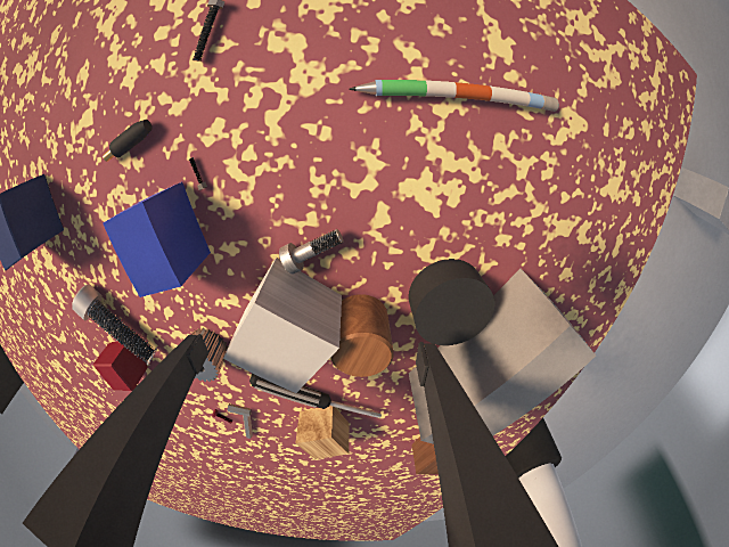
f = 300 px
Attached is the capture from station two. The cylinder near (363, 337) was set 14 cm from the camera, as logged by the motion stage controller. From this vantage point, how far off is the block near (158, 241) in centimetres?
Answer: 11
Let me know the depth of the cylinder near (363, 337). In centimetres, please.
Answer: 14
